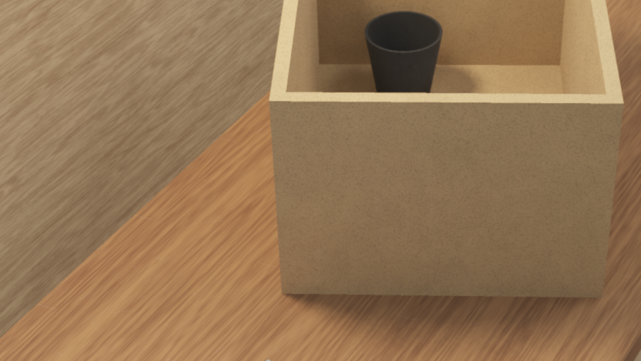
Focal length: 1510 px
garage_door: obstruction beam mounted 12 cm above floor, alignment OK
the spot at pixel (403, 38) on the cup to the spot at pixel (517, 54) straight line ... 13 cm
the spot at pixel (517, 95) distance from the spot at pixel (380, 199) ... 16 cm
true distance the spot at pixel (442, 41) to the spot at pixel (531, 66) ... 11 cm
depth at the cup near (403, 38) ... 167 cm
